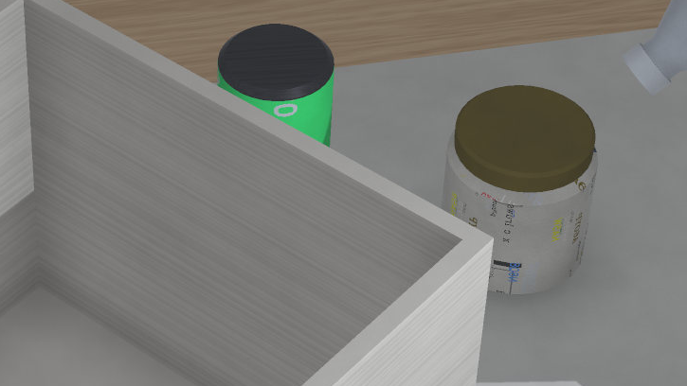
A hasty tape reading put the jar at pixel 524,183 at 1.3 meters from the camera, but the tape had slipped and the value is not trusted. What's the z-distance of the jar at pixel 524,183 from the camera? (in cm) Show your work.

True size ~ 11.9 cm
Edge pixels: (502, 292), (532, 86)
Size in pixels = sqrt((532 - 502)**2 + (292 - 86)**2) = 208 px
Focal length ~ 2460 px
Depth = focal length * true size / size in pixels = 2460 * 11.9 / 208 = 140.7 cm
